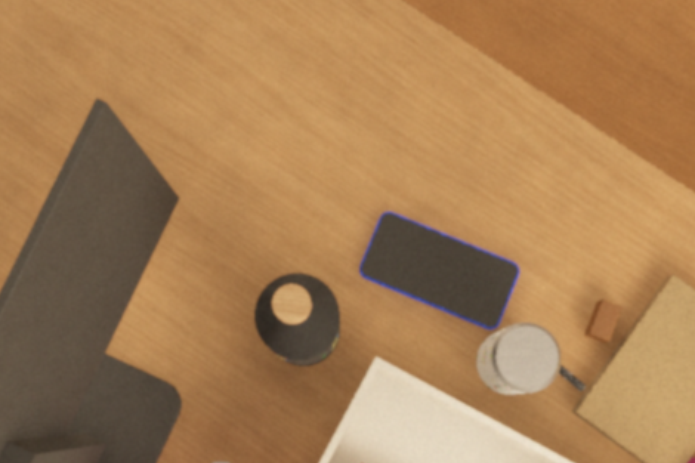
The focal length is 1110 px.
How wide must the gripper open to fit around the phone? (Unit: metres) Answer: about 0.075 meters
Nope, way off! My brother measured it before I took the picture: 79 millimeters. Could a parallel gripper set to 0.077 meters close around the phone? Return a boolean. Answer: false
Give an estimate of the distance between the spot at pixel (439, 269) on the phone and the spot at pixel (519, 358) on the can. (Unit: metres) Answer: about 0.171 meters
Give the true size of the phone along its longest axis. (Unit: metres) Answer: about 0.165 meters
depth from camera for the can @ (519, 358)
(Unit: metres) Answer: about 1.091 meters
